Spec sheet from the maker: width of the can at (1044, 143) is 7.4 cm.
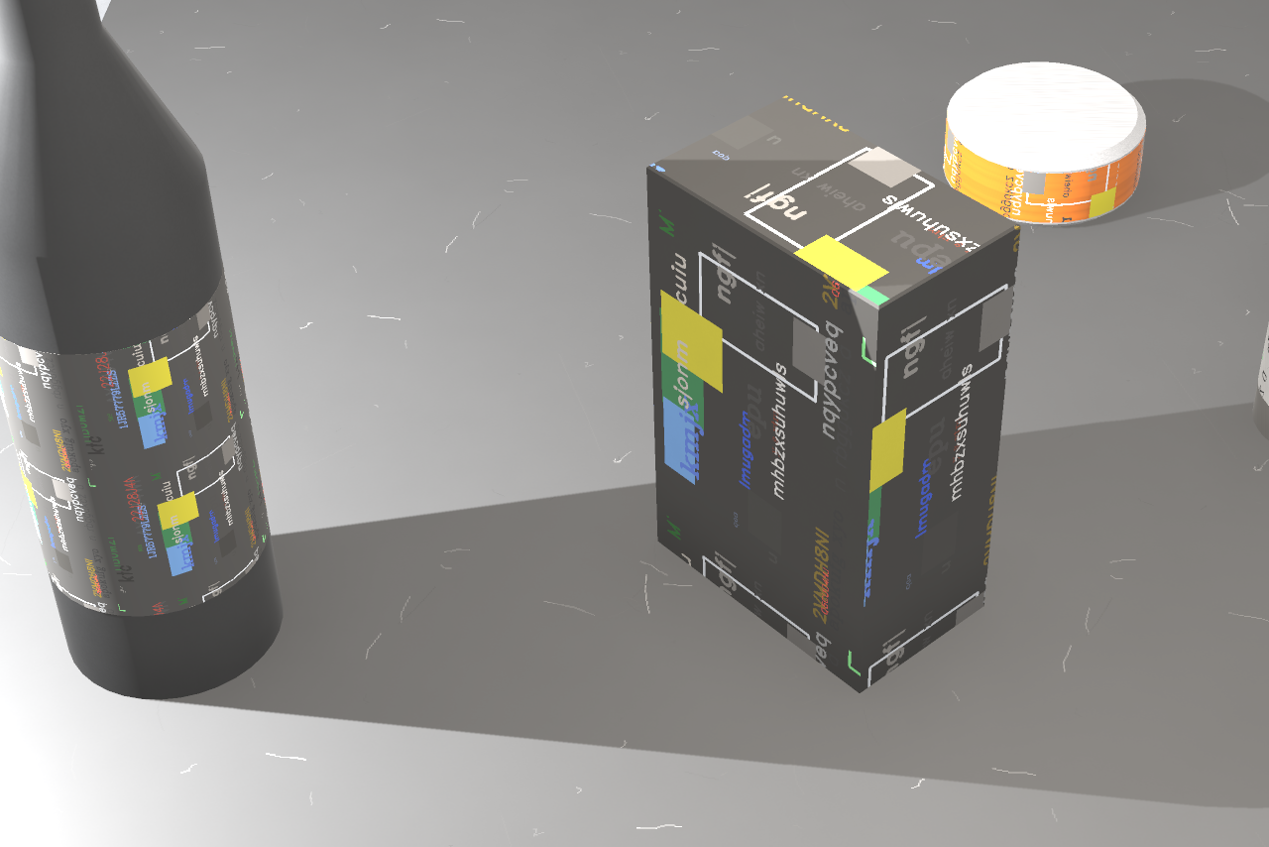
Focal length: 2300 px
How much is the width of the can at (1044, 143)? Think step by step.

Physical span: about 7.4 cm, as given
So the width is 7.4 cm.
